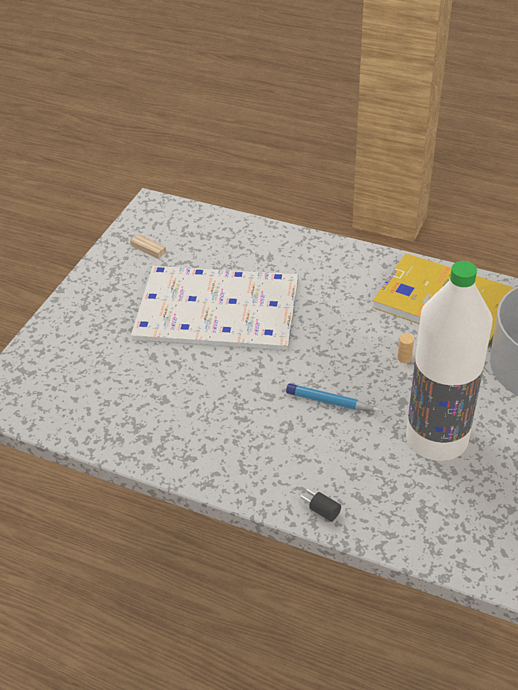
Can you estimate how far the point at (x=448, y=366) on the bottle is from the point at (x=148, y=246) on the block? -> ~66.2 cm
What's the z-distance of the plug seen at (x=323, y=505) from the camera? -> ~123.5 cm
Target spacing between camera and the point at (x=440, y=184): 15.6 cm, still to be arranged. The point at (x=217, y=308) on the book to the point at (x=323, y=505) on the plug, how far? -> ~42.4 cm
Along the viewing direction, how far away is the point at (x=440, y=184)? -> ~326.4 cm
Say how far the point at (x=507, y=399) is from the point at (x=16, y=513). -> ~140.6 cm
